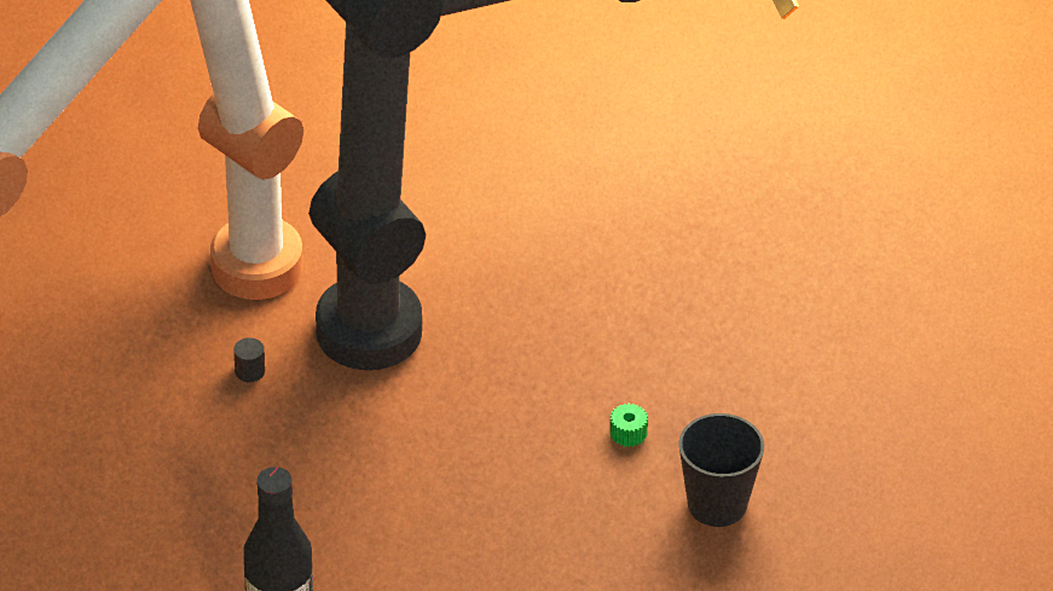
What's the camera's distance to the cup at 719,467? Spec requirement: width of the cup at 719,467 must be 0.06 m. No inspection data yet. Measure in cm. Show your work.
Physical span: about 6.8 cm
Endpoints: (682, 470), (758, 470)
Apparent span = 758 - 682 = 76 px
Focal length: about 4250 px
Depth = focal length * physical span / apparent span = 4250 * 6.8 / 76 = 380.3 cm
